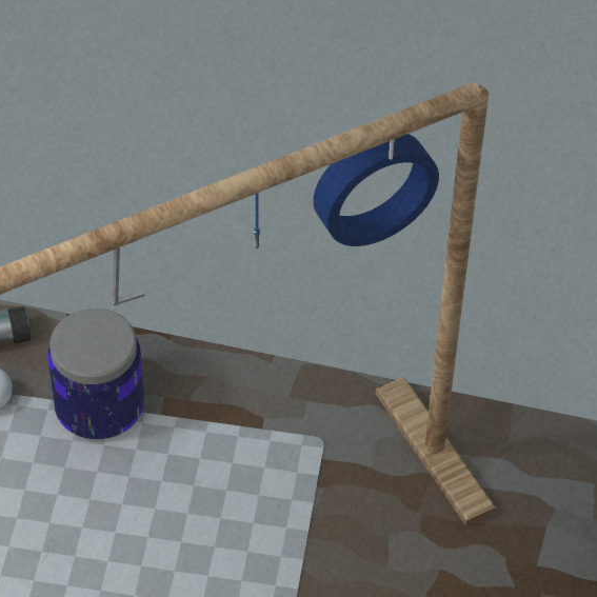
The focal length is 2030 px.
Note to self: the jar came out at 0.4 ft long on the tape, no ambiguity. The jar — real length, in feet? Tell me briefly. The overall length of the jar works out to 0.4 ft.
